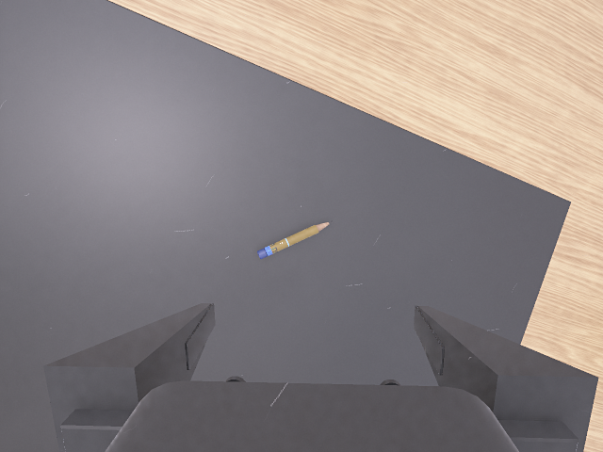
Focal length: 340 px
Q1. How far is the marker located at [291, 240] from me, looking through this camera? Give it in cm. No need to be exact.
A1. 43 centimetres

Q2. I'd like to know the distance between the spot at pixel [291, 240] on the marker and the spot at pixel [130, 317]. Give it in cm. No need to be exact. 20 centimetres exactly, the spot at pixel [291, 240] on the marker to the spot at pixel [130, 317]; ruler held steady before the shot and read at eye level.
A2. 20 centimetres

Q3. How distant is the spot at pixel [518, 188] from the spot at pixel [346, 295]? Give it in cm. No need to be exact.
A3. 28 centimetres

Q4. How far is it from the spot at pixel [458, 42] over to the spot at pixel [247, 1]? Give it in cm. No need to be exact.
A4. 66 centimetres

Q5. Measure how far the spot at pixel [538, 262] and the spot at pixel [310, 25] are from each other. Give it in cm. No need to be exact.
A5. 87 centimetres

